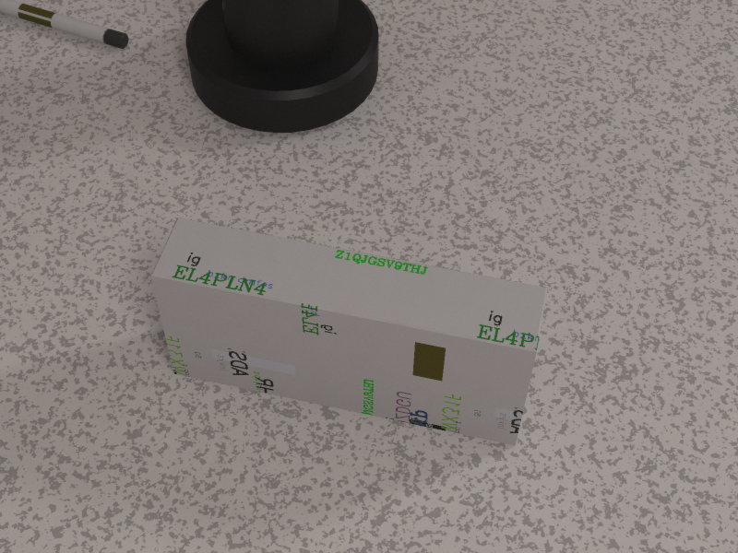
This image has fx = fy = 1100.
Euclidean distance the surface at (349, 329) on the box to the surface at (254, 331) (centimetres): 5
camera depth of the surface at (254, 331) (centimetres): 52.9
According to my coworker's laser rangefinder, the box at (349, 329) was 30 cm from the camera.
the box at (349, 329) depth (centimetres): 30
